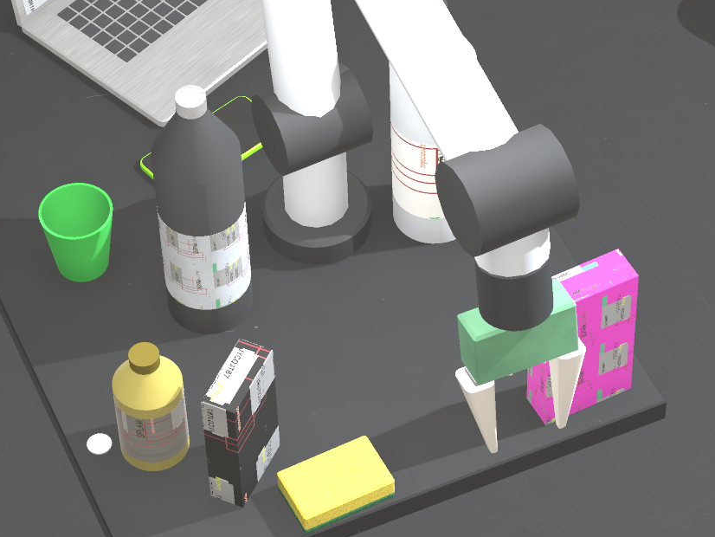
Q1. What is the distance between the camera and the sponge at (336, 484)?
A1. 302 cm

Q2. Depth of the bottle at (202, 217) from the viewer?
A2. 304 cm

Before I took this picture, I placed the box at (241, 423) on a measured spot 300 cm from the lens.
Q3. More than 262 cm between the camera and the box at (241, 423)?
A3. yep

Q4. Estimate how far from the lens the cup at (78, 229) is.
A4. 330 cm

